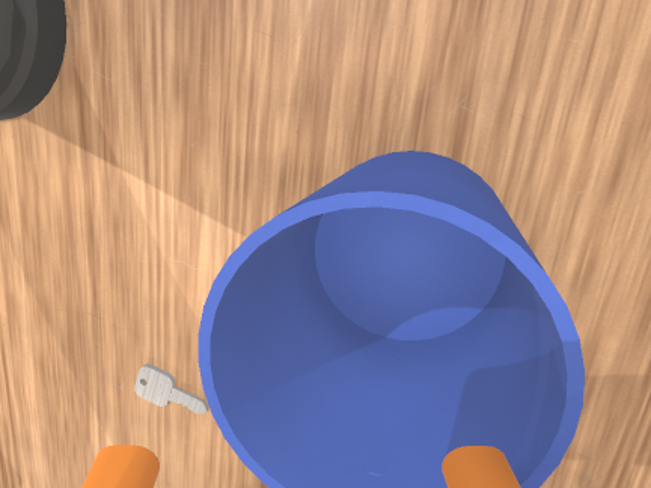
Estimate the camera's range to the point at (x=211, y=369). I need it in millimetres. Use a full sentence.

The distance from the camera to the point at (x=211, y=369) is 115 mm.

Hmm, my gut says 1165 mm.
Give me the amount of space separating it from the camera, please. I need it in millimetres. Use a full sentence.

The camera is separated from the point at (x=211, y=369) by 115 mm.

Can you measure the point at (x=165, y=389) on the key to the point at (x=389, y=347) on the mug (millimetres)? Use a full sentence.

Going straight from the point at (x=165, y=389) on the key to the point at (x=389, y=347) on the mug covers 119 mm.

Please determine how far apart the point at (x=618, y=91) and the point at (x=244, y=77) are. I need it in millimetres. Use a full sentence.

A straight line from the point at (x=618, y=91) to the point at (x=244, y=77) would be 134 mm long.

